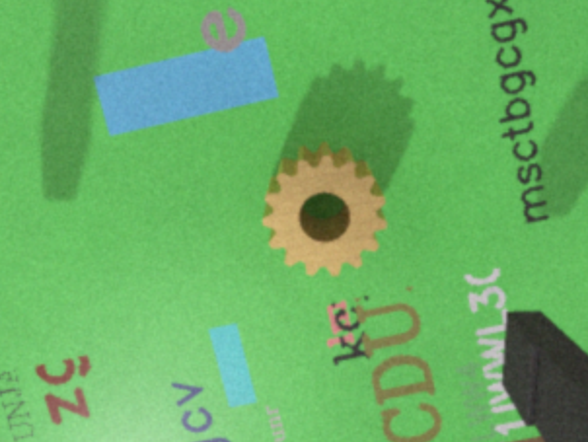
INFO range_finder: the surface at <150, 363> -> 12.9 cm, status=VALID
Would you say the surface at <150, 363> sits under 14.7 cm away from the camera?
yes
